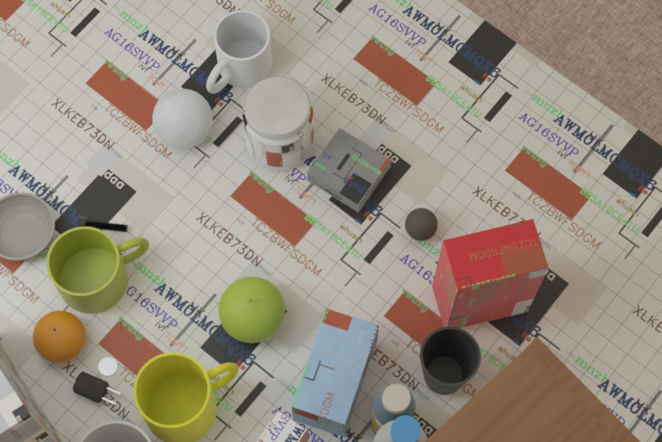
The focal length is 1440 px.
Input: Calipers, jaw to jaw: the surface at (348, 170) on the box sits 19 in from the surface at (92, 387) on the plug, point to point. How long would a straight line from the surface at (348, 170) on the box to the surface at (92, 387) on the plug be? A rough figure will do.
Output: The vector from the surface at (348, 170) on the box to the surface at (92, 387) on the plug has a length of 19 in.
